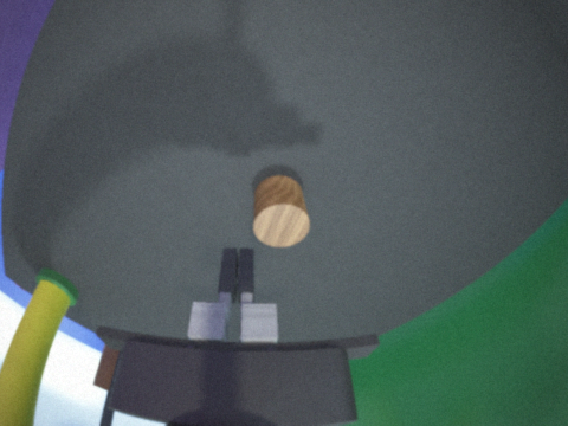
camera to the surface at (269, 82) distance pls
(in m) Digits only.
0.17

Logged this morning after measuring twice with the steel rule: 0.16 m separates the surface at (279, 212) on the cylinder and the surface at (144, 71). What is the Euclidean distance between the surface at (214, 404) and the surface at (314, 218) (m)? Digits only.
0.21

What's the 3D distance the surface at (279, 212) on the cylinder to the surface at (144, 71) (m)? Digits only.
0.16

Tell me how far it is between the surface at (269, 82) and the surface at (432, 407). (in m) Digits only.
0.64

